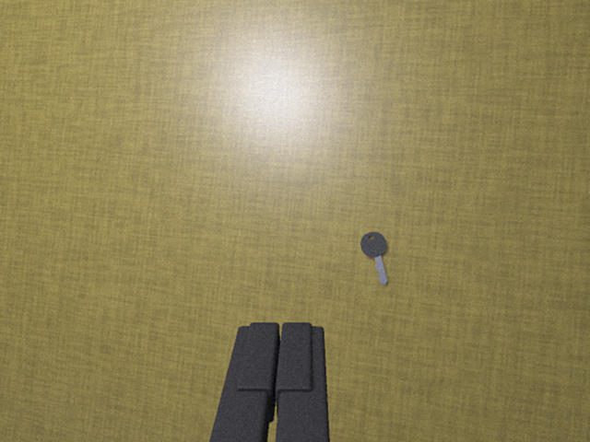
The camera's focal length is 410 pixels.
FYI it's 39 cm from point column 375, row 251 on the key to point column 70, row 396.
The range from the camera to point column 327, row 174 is 41.9 cm.
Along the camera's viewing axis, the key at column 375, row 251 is 39.9 cm out.
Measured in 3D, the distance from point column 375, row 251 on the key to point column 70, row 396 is 39 cm.
